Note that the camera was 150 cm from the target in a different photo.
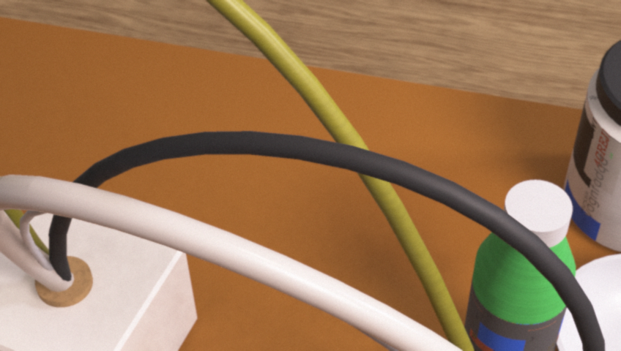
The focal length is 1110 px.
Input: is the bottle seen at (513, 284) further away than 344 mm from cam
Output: yes
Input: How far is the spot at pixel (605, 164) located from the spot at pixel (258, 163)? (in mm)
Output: 224 mm
